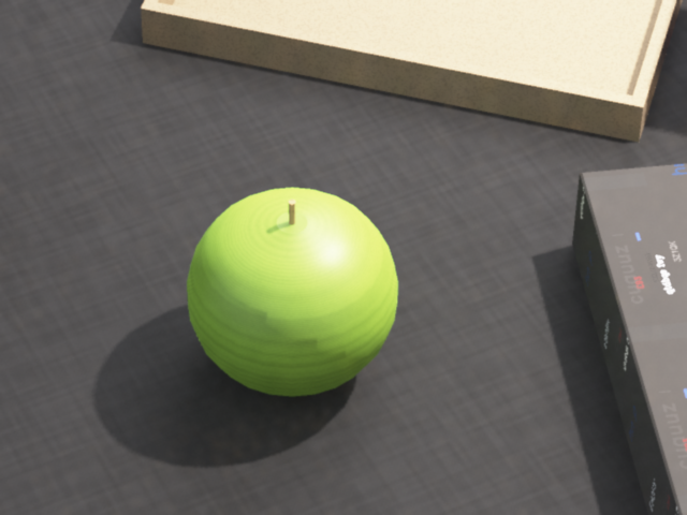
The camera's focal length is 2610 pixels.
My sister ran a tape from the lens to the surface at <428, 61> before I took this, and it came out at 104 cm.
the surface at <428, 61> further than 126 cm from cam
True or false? false
